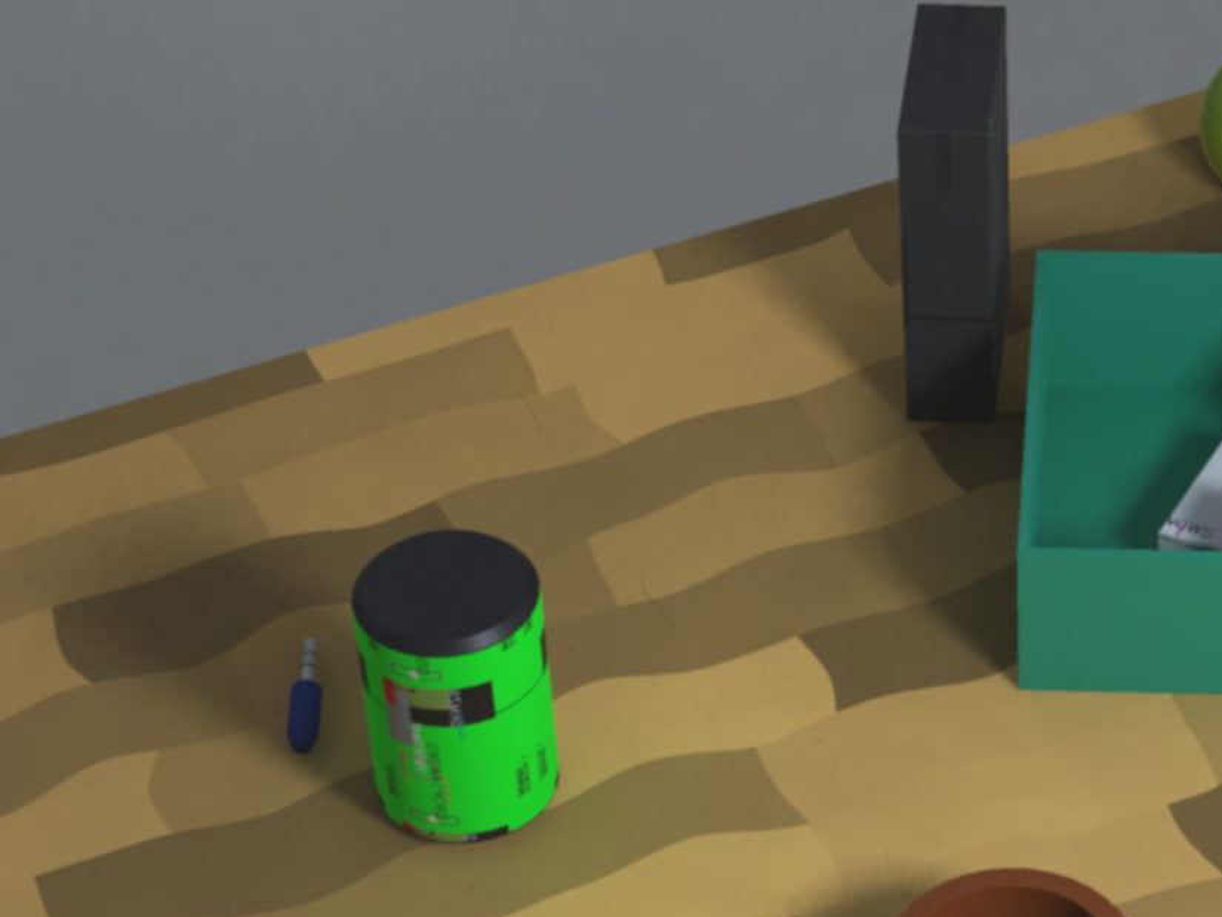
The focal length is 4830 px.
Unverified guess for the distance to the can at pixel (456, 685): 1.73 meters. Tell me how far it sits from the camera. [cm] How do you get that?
Real span ≈ 12.7 cm
Edges: (438, 530), (473, 842)
Span in the image = √((473 - 438)² + (842 - 530)²) = 314 px
Depth = focal length × real span / span in the image = 4830 × 12.7 / 314 = 195.4 cm
